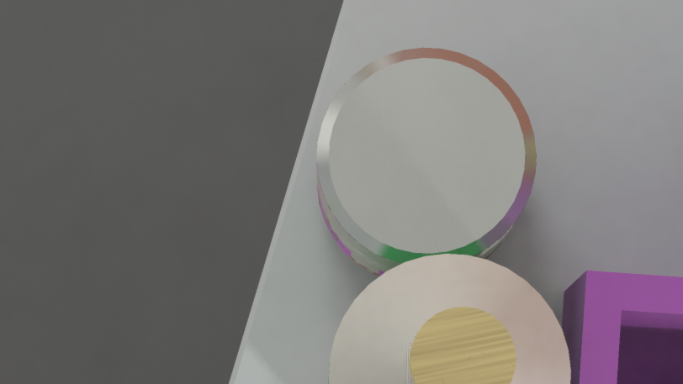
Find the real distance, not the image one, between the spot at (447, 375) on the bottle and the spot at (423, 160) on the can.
207 millimetres.
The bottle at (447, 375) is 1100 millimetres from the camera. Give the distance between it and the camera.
1100 millimetres.
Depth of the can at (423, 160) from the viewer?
1301 millimetres.
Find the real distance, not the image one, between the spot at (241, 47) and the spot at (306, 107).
48 millimetres.
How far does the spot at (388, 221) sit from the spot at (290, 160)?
755 millimetres.
